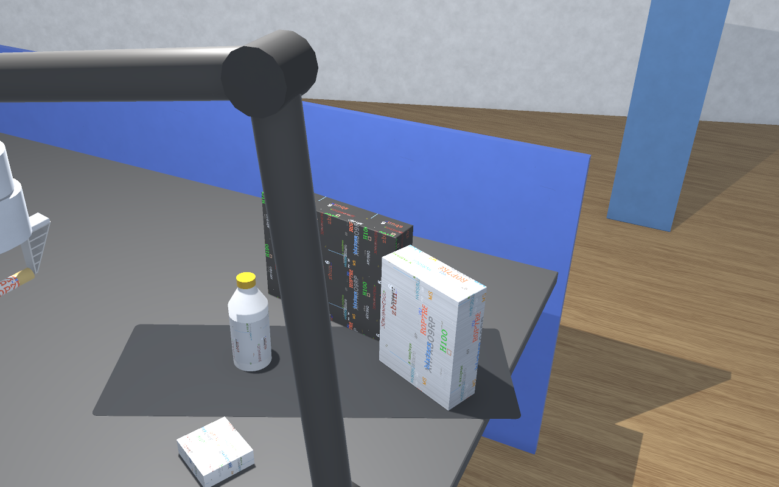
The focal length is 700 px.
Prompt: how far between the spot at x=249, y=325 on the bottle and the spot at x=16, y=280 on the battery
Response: 0.407 m.

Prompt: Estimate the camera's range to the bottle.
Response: 1.113 m.

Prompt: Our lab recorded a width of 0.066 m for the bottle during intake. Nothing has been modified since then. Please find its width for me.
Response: 0.066 m.

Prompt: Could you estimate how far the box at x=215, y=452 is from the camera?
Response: 1.036 m.

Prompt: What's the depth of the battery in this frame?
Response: 0.817 m.

